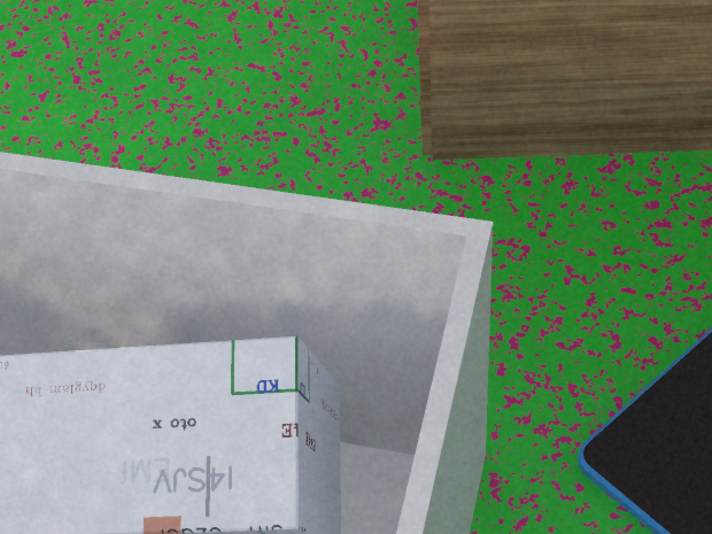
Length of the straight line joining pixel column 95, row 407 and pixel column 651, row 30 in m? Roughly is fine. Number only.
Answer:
0.33
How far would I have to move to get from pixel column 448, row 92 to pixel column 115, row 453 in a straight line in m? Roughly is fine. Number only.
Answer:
0.29
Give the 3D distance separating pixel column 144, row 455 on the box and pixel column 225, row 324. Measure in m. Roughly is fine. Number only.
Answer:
0.11
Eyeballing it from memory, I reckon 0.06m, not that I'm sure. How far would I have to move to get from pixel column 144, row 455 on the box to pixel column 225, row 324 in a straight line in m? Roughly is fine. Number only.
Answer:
0.11
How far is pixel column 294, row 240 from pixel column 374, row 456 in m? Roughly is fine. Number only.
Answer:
0.15
